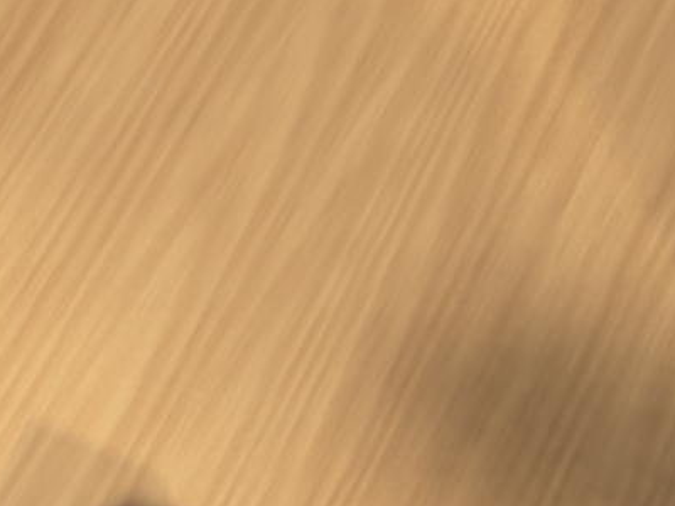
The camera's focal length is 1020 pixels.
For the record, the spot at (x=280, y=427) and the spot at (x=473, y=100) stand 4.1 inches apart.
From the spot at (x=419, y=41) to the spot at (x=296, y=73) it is 1.4 inches.
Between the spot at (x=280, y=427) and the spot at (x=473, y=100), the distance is 4.1 inches.
